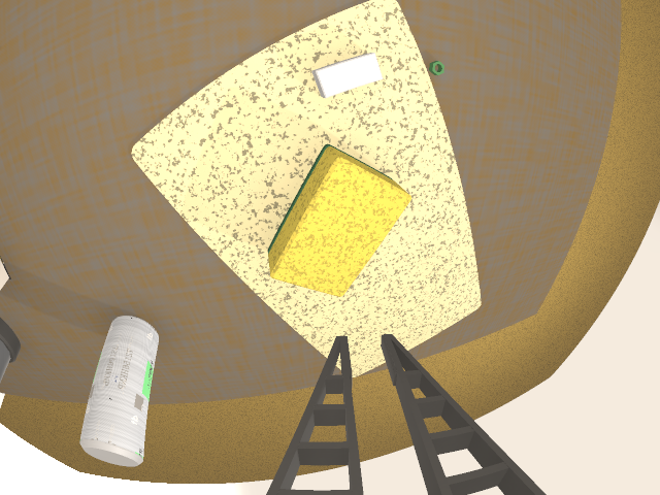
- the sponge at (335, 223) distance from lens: 7.2 inches
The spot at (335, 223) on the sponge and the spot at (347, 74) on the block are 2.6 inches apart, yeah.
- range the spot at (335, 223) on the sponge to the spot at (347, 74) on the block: 2.6 inches
